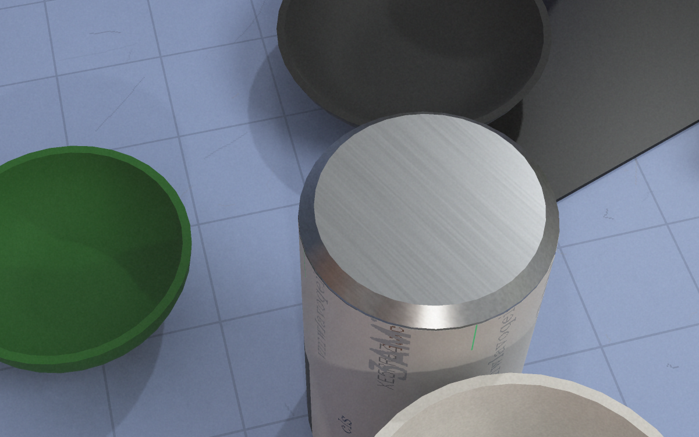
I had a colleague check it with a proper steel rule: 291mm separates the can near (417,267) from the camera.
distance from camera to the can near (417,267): 291mm
